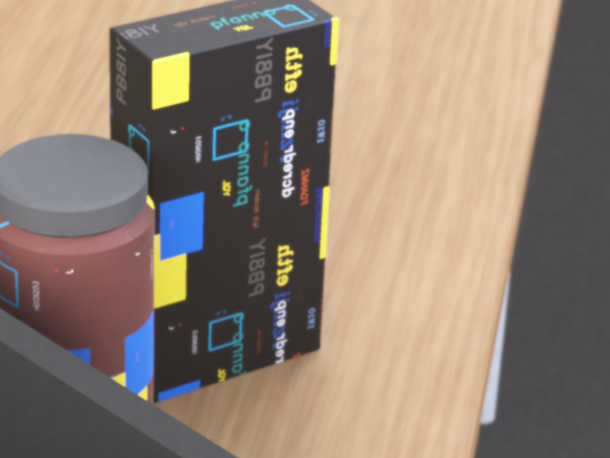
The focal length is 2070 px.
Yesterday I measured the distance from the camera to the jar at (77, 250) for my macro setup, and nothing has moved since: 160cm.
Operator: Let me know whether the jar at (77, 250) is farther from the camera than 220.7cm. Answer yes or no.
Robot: no
